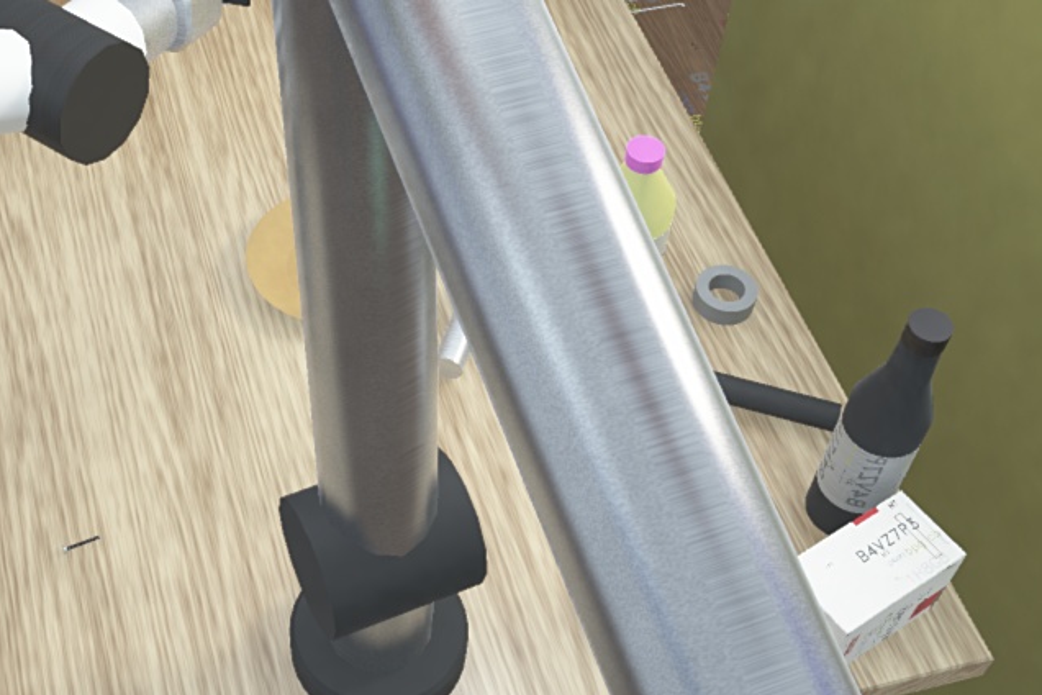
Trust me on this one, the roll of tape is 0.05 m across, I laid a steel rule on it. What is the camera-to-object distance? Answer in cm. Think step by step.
Real span = 5.0 cm (given)
Edges: (695, 285), (754, 304)
Span in pixels = √((754 - 695)² + (304 - 285)²) = 62 px
Focal length ≈ 1510 px
Distance from the camera = focal length · real span / span in pixels = 1510 · 5.0 / 62 = 121.8 cm
